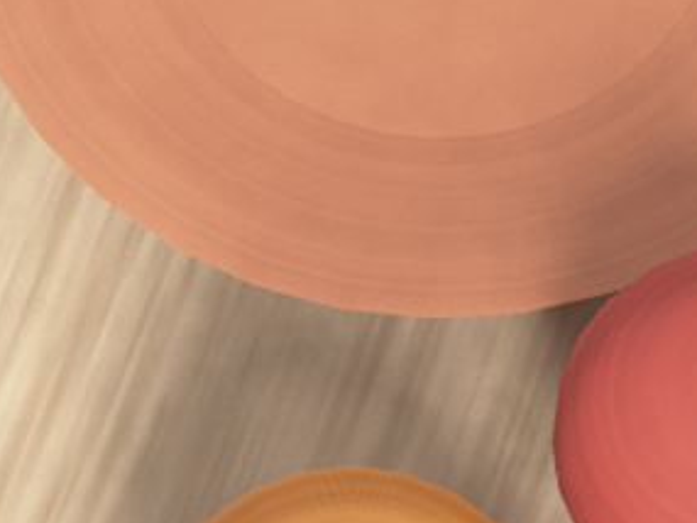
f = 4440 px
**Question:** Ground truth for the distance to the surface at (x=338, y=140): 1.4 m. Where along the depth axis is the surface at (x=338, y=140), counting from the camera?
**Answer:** The z-distance from the camera to the surface at (x=338, y=140) is 1.4 m.

